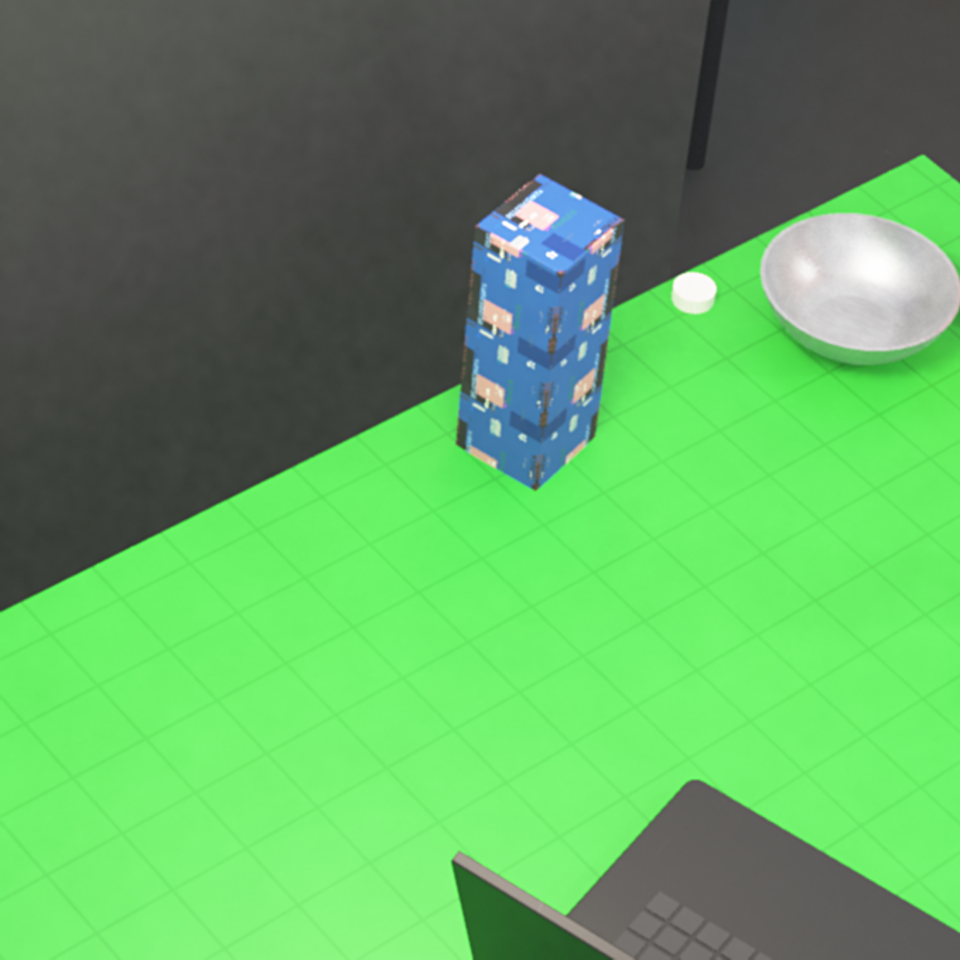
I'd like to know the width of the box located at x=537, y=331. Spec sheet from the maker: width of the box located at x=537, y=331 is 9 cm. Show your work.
Real size = 9.0 cm (as stated)
No estimate is needed, so the answer is 9.0 cm.
